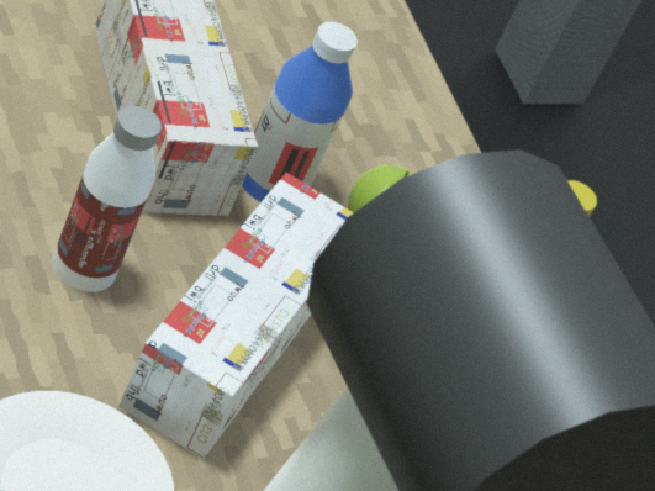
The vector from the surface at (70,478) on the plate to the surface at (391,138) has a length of 47.9 centimetres.
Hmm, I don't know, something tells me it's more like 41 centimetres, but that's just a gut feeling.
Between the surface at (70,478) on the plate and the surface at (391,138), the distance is 47.9 centimetres.
